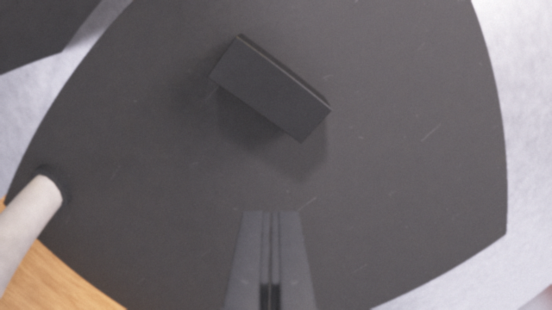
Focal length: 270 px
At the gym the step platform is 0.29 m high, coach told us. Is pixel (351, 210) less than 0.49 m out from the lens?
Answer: Yes.
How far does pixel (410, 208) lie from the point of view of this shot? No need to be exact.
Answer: 0.4 m.
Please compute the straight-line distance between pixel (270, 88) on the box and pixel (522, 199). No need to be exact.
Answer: 1.9 m.
